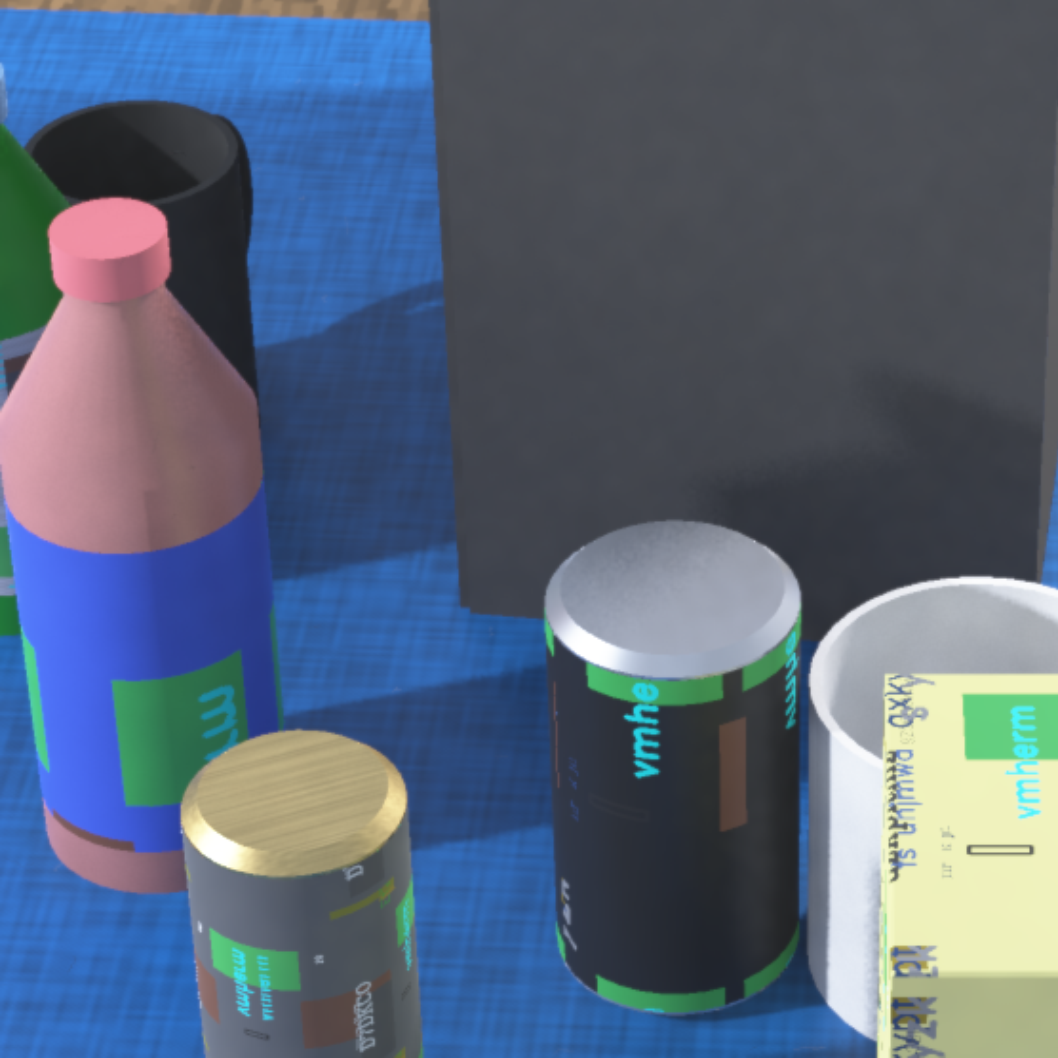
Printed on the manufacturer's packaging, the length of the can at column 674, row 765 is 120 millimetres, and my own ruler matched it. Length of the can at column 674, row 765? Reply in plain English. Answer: Along its longest axis, the can at column 674, row 765 measures 120 millimetres.
